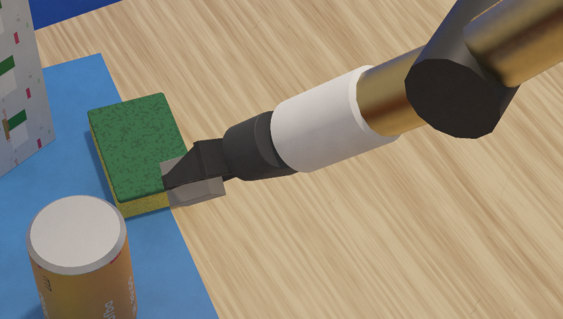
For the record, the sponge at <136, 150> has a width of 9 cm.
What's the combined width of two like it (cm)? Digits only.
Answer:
18
